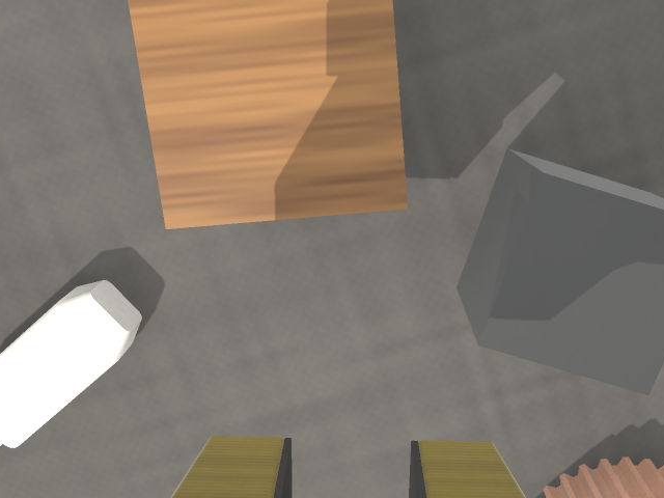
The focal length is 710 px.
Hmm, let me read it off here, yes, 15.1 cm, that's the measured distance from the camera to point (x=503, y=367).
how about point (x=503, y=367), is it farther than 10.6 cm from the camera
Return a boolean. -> true
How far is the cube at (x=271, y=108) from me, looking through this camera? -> about 10.2 cm
